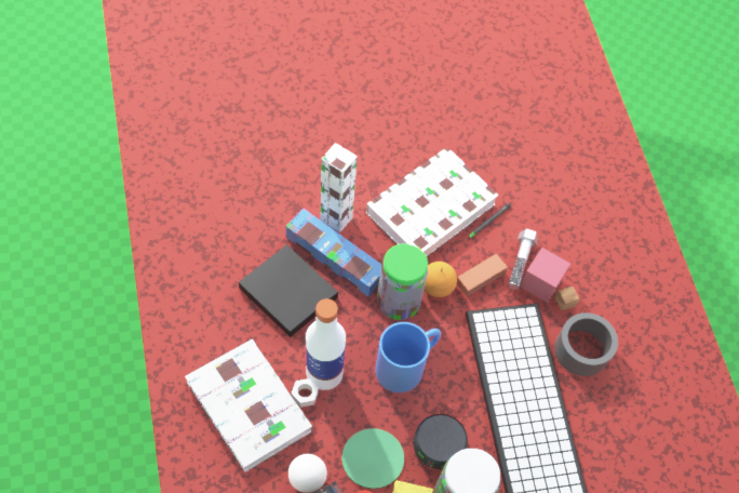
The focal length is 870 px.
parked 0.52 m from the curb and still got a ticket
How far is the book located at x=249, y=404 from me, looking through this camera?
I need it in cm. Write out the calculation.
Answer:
True size ≈ 18.4 cm
Edges: (219, 358), (279, 450)
Size in pixels = √((279 - 219)² + (450 - 358)²) = 110 px
Distance = focal length × true size / size in pixels = 870 × 18.4 / 110 = 145.5 cm
